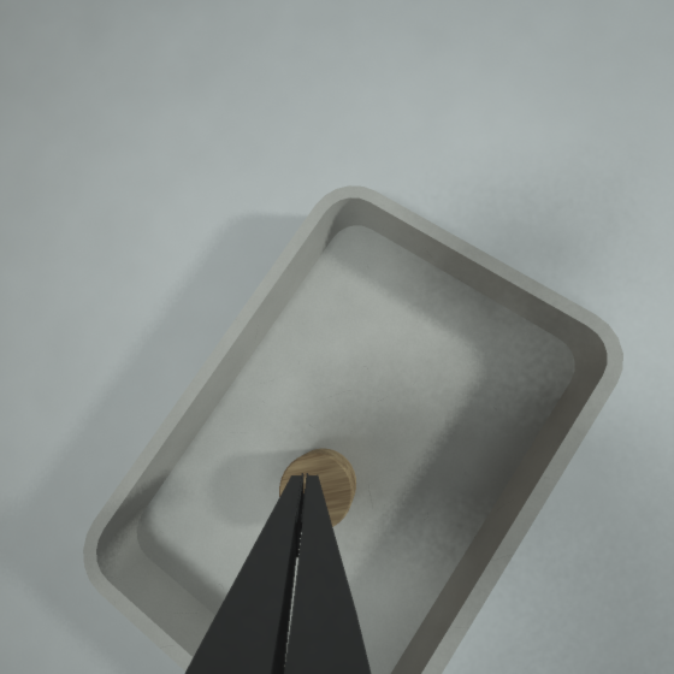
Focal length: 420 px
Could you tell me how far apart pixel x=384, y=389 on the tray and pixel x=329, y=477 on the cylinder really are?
4.5 cm
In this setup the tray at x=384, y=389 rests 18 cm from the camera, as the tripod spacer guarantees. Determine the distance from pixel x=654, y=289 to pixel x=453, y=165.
10.2 cm
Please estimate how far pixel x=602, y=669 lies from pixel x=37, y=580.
23.3 cm
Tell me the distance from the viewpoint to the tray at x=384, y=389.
18 cm
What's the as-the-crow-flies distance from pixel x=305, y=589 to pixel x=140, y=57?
26.8 cm
